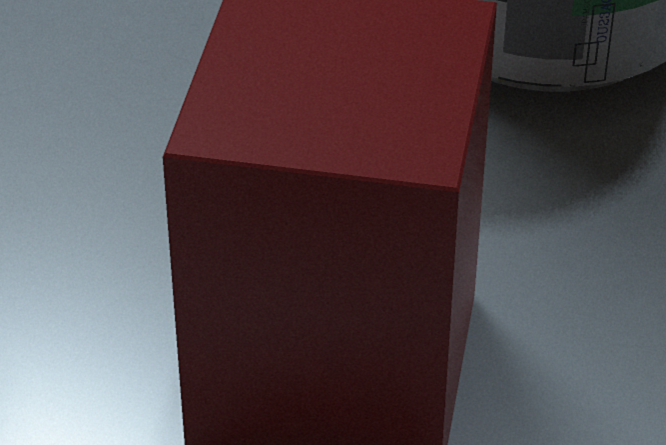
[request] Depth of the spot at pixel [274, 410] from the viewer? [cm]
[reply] 34.2 cm
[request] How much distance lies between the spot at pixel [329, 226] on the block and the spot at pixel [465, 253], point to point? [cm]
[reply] 3.8 cm
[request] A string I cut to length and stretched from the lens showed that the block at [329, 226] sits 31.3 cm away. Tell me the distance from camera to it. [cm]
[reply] 31.3 cm
